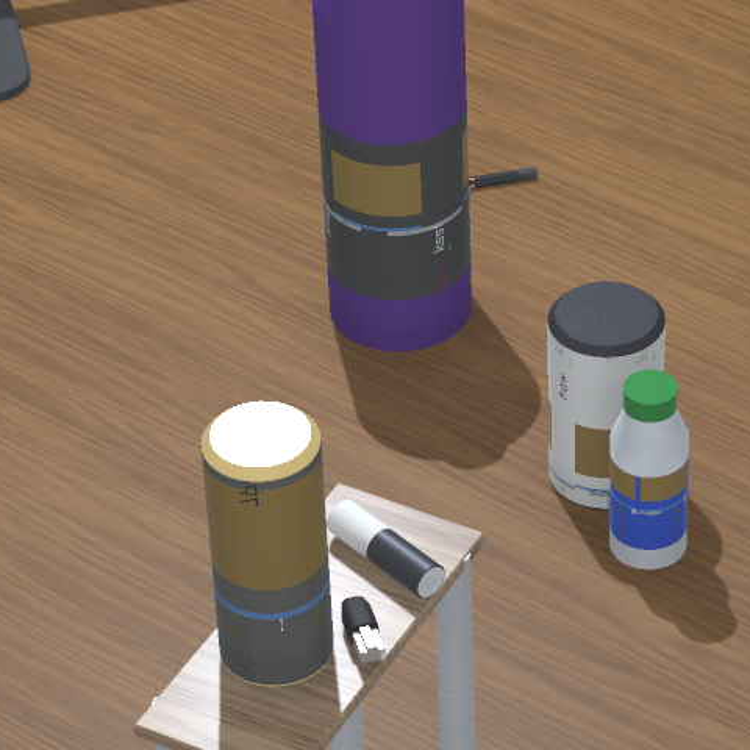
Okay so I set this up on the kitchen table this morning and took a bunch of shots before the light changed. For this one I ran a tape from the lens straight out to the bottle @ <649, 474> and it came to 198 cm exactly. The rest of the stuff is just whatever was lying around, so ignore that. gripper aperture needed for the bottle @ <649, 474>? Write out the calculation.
Depth: about 198.0 cm (your figure)
Opposite edges: (610, 469), (688, 469)
Size in the image = 688 - 610 = 78 px
Focal length: about 3560 px
Real size = depth * size in the image / focal length = 198.0 * 78 / 3560 = 4.3 cm
